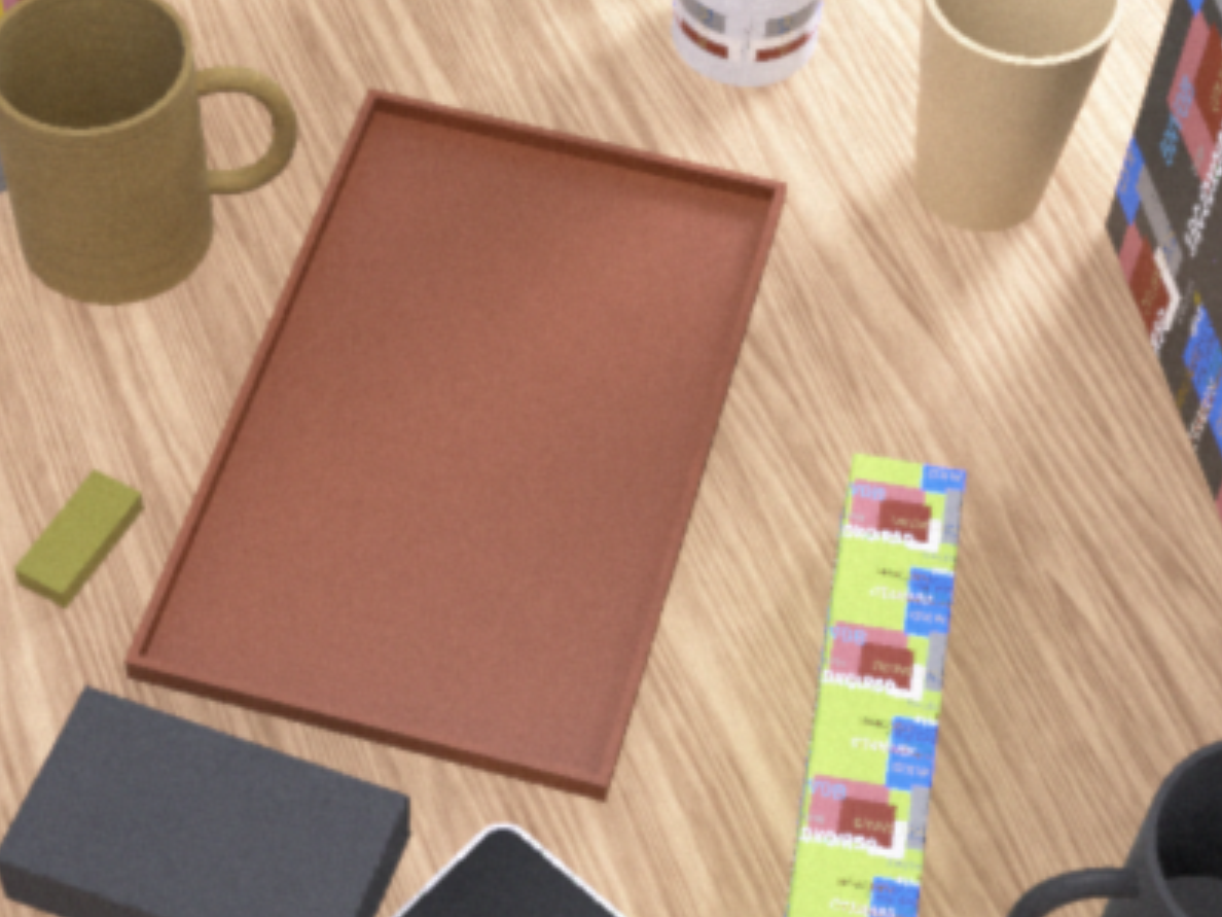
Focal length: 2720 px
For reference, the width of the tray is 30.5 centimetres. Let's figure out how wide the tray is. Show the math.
True size ~ 30.5 cm (from the question)
There's nothing to calculate: the width is 30.5 cm.
